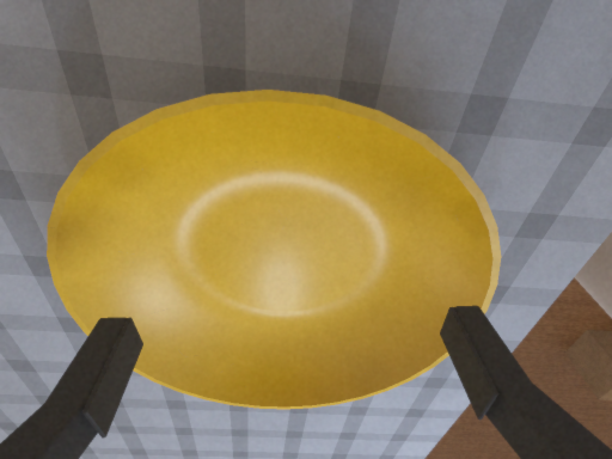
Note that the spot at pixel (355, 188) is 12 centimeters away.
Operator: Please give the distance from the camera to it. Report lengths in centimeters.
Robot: 12 centimeters
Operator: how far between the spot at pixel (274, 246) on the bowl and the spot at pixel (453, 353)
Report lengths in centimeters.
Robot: 7.6 centimeters
